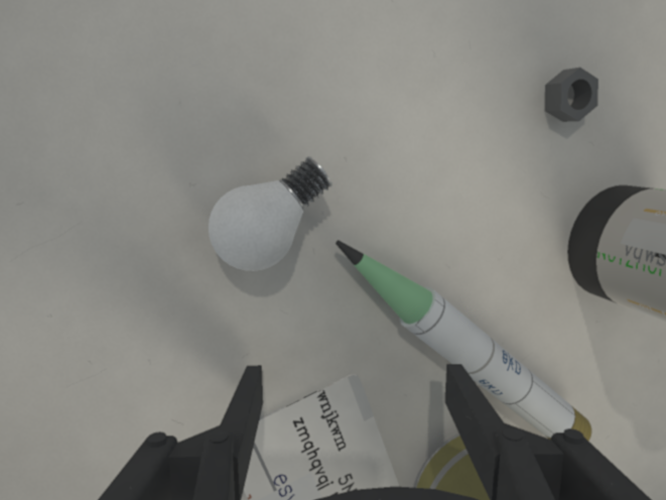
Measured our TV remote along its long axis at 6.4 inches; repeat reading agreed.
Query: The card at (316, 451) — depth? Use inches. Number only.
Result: 7.5
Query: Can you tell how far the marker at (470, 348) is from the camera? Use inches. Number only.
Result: 7.2
